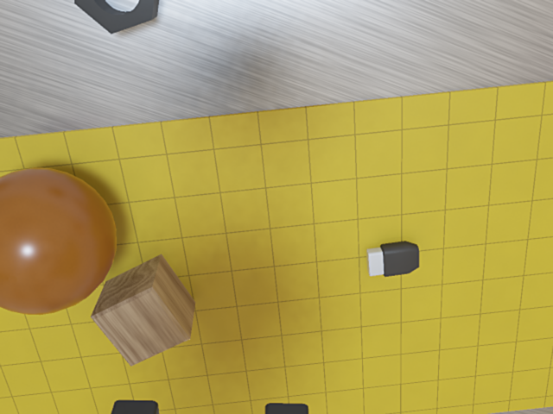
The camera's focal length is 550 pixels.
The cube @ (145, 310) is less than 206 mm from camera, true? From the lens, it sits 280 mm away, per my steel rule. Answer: No.
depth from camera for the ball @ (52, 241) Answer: 233 mm.
